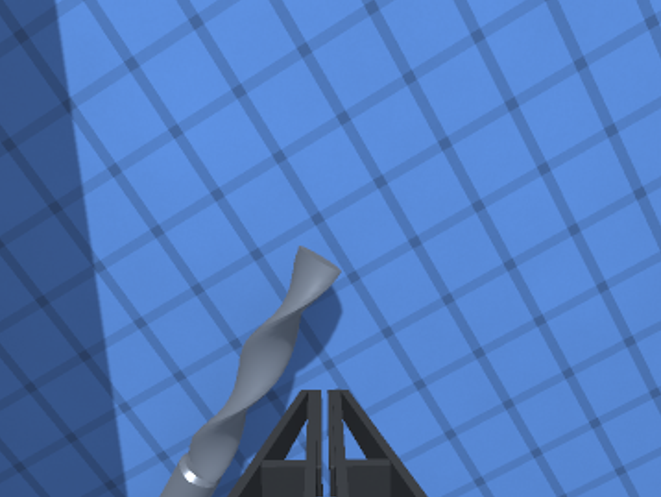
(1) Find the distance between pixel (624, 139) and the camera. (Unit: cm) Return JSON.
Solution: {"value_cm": 14}
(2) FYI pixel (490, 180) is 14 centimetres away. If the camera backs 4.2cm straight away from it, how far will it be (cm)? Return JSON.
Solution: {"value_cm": 18.2}
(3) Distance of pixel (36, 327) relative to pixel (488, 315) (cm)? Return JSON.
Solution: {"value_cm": 12}
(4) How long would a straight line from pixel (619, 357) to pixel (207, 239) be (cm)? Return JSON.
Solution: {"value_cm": 11.6}
